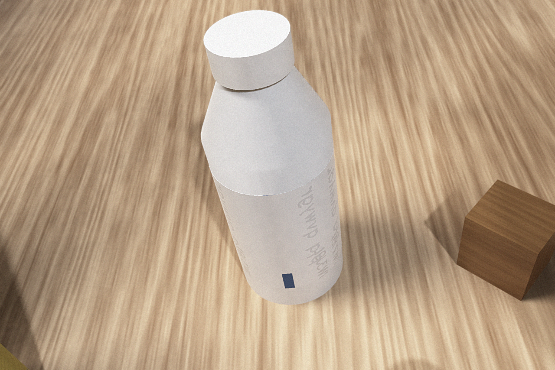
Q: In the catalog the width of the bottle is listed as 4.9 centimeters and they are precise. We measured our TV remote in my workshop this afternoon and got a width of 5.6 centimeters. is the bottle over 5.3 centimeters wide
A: Nope
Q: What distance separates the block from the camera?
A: 22.4 centimeters
